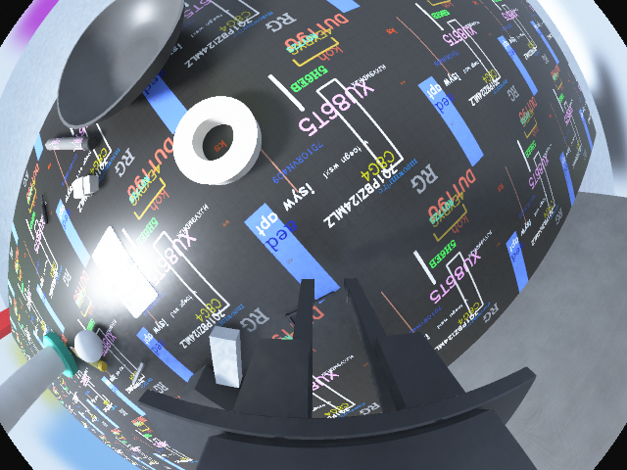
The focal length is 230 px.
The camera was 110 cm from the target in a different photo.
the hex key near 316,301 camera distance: 18.1 cm
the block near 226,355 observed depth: 17.1 cm
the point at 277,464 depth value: 2.5 cm
